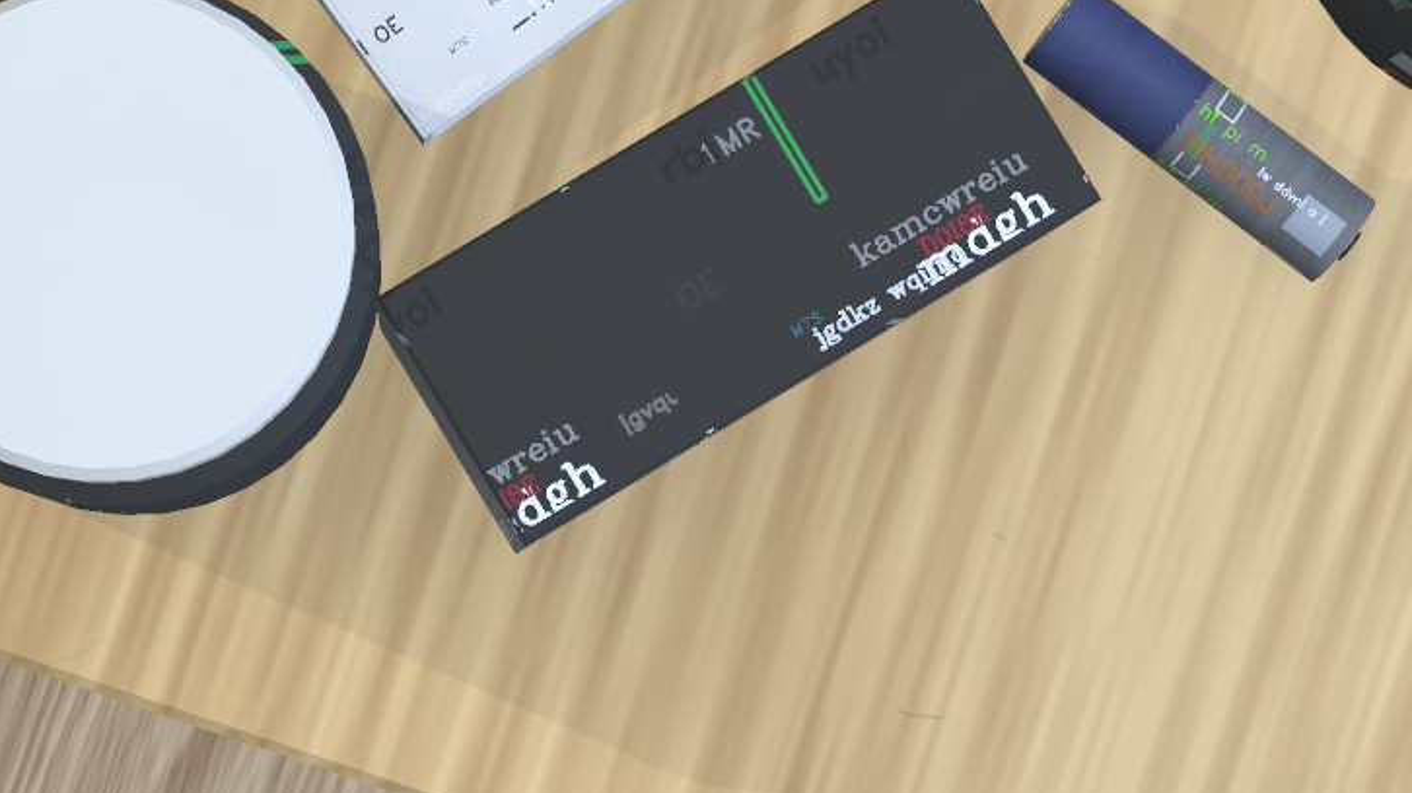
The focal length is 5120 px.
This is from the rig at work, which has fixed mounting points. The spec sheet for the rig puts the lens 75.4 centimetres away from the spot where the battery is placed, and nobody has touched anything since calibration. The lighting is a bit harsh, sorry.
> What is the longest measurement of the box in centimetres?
9.2
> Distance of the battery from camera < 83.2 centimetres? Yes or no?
Yes.
